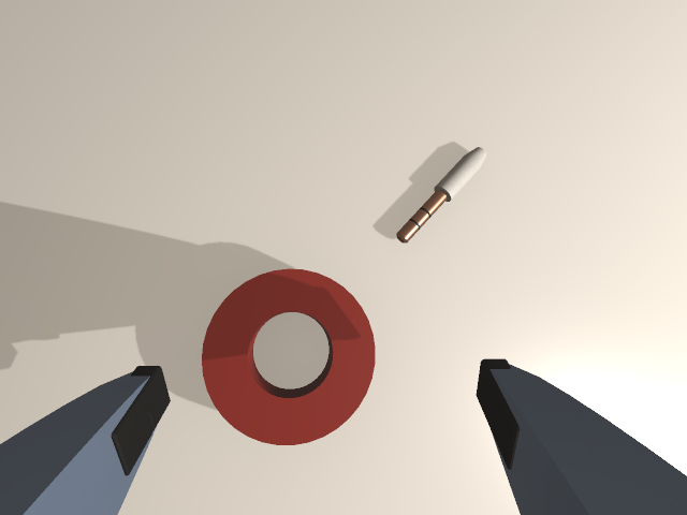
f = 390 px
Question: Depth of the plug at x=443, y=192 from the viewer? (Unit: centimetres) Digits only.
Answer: 17.6

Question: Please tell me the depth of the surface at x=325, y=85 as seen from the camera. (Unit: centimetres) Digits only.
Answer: 18.5

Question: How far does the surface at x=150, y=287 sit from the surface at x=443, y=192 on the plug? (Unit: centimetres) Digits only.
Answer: 13.4

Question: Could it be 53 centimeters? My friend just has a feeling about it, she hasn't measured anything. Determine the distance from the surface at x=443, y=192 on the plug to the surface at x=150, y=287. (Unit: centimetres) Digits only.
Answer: 13.4

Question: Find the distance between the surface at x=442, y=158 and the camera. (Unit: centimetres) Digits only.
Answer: 18.7

